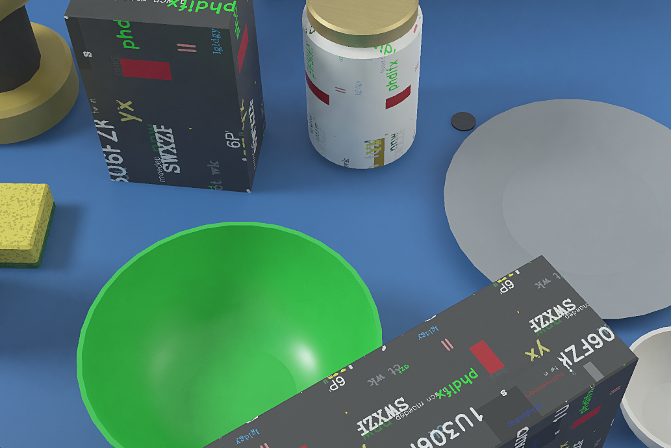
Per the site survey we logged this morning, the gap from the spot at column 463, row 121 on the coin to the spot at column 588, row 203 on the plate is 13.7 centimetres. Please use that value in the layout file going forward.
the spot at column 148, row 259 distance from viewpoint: 75.8 centimetres.
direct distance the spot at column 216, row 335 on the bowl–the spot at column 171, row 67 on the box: 20.3 centimetres.
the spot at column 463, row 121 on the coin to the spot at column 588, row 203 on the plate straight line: 13.7 centimetres.
